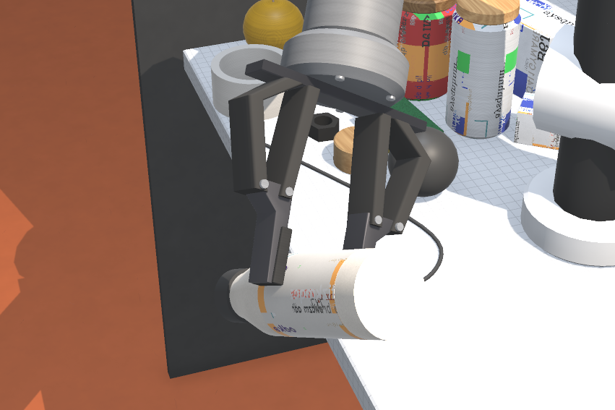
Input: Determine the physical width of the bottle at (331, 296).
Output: 4.2 cm
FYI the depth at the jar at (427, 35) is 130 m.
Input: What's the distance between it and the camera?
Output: Roughly 128.1 cm. The 130 m figure must have the wrong number or unit.
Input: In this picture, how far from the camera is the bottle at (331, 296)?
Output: 53.8 cm
